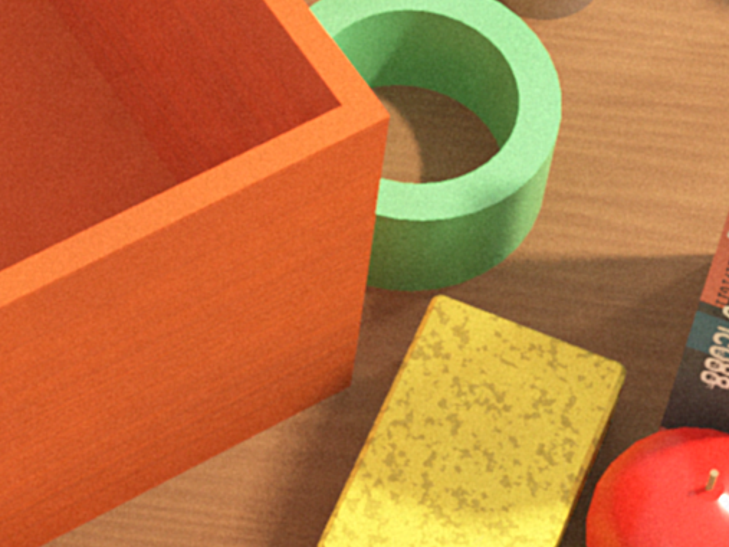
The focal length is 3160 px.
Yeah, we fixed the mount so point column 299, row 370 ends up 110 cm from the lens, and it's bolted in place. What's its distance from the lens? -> You said it's 110 cm.
